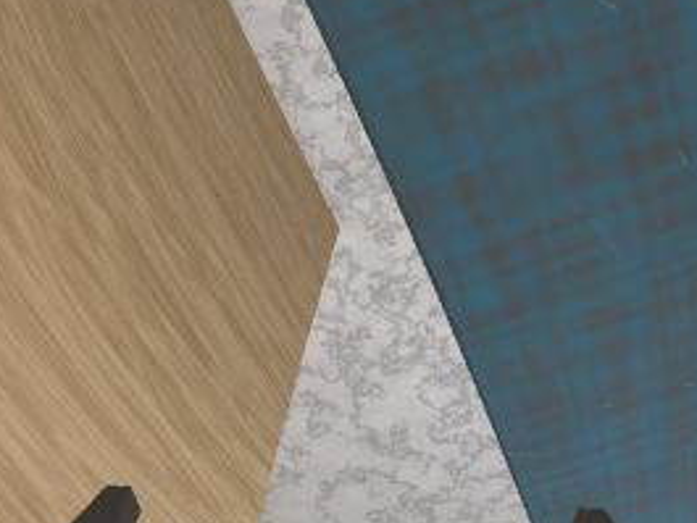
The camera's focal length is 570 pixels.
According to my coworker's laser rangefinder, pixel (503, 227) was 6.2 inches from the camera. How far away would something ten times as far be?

62 inches

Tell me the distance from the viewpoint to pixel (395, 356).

Approximately 41.1 inches

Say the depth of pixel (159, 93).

Approximately 19.9 inches

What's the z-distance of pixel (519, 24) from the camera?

Approximately 5.2 inches

